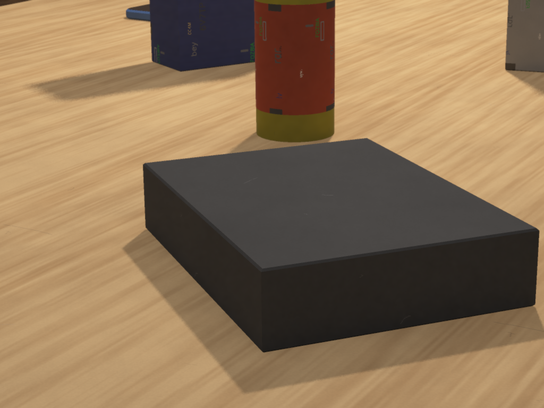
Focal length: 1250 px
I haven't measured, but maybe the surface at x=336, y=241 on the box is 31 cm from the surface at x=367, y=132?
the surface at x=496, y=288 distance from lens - 44 cm
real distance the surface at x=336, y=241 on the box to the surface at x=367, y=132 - 26.9 cm
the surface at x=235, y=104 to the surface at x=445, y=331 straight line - 35.7 cm
